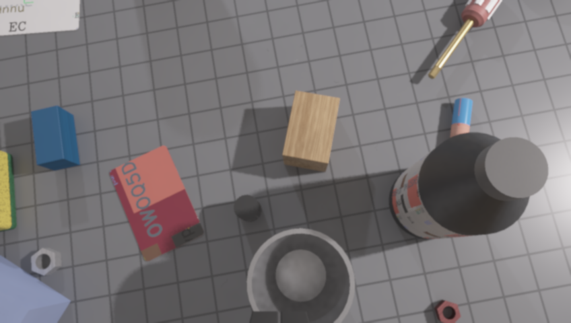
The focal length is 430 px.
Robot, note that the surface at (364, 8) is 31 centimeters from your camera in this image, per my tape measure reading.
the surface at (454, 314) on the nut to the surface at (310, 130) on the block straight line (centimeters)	14.2
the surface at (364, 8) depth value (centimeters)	31
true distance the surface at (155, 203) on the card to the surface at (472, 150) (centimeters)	19.8
